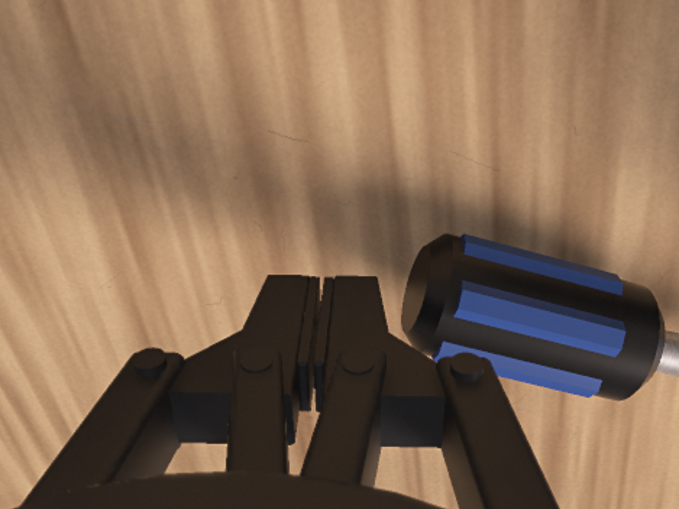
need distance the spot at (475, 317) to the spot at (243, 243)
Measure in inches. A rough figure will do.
~2 inches

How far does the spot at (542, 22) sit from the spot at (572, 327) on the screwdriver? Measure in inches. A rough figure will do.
~2 inches

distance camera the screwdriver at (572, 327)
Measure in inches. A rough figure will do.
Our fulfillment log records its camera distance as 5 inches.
5 inches

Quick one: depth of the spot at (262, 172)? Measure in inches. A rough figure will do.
~5 inches

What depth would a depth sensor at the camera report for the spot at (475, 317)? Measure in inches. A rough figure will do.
~5 inches

